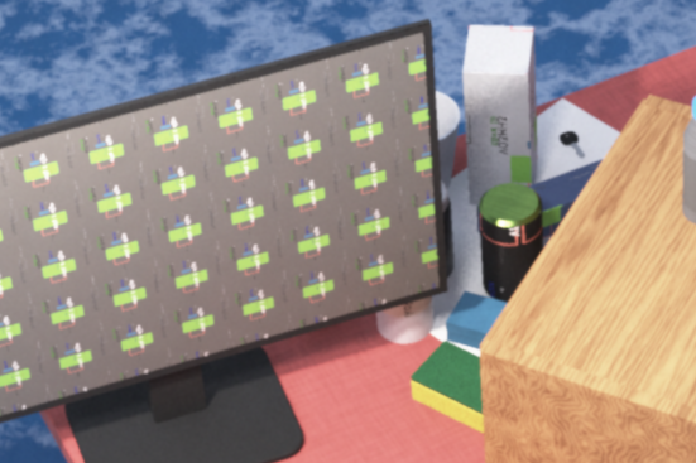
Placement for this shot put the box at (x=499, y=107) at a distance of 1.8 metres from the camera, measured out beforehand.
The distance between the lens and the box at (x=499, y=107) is 1.8 metres.
